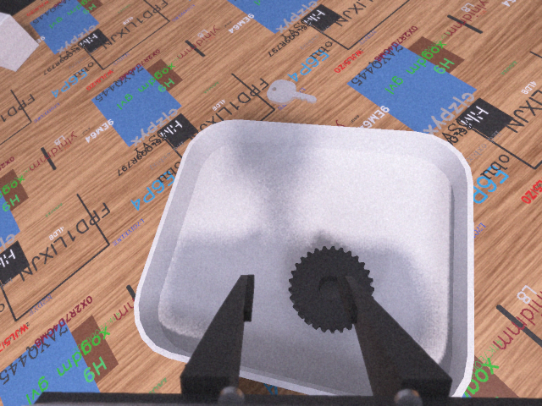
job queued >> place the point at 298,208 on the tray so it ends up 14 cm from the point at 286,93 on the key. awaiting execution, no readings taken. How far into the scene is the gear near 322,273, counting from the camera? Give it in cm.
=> Somewhere near 20.2 cm.
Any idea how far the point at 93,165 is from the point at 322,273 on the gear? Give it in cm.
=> Just about 21.7 cm.
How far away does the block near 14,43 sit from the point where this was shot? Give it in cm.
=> 35.2 cm or so.
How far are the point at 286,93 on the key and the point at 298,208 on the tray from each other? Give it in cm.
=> ~10.4 cm
